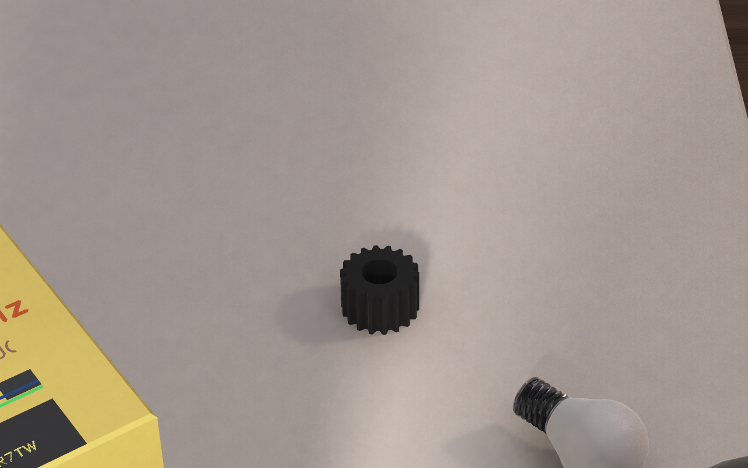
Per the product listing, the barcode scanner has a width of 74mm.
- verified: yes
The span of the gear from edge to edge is 26mm.
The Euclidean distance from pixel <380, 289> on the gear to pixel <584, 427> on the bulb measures 94mm.
